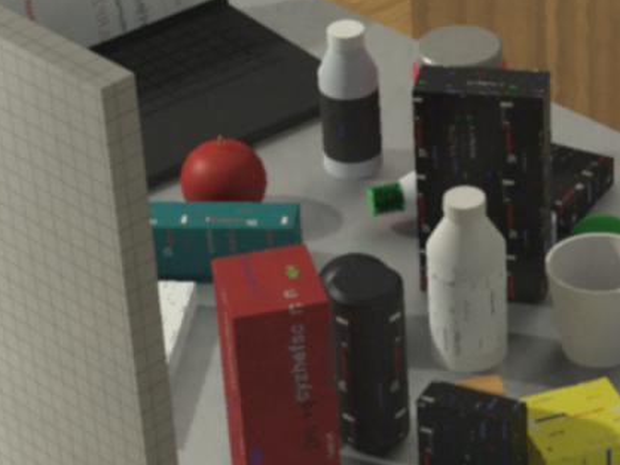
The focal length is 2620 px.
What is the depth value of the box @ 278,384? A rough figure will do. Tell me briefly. Approximately 6 feet.
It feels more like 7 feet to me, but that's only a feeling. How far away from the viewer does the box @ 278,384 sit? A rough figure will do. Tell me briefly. Depth: 6 feet.
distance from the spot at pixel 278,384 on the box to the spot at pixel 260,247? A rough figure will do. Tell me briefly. Approximately 1 foot.
